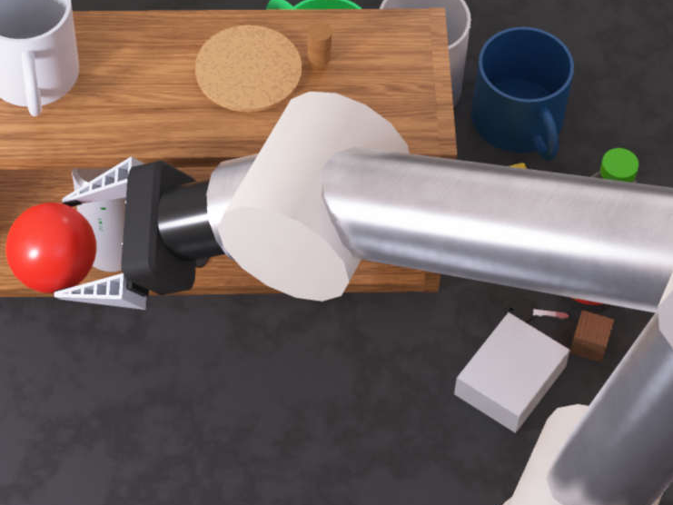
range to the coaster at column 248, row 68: 1.6 meters.
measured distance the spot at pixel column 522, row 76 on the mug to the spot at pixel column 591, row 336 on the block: 0.3 meters.
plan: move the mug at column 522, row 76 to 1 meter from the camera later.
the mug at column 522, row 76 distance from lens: 1.9 meters.
